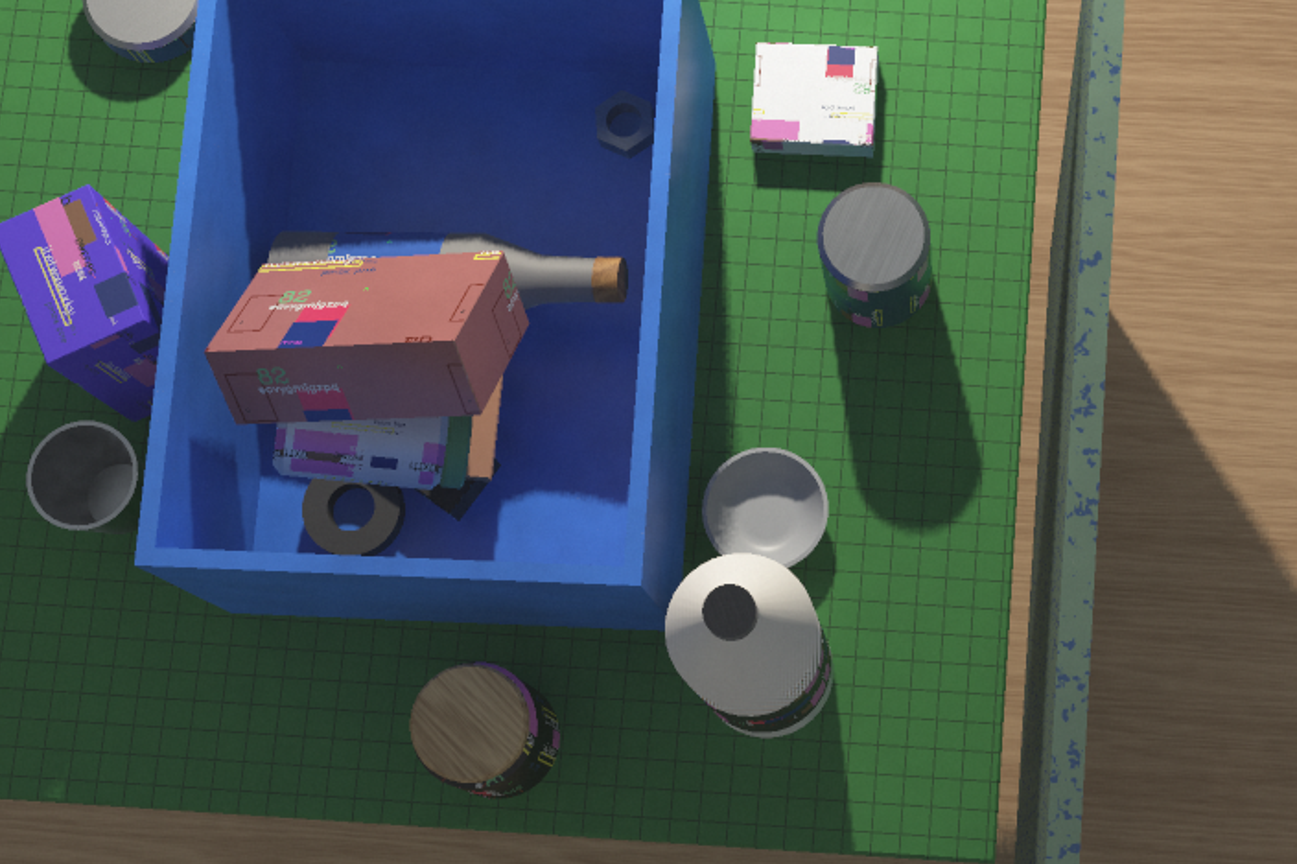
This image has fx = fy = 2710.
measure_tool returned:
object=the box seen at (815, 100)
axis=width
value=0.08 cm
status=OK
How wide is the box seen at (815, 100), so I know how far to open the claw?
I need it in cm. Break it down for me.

0.08 cm can't be right, so I'll go by the picture.
Distance from the camera ~ 187.3 cm
Opposite edges: (754, 97), (875, 102)
Span in the image = sqrt((875 - 754)**2 + (102 - 97)**2) = 121 px
Actual span = distance from the camera * span in the image / focal length = 187.3 * 121 / 2710 = 8.4 cm
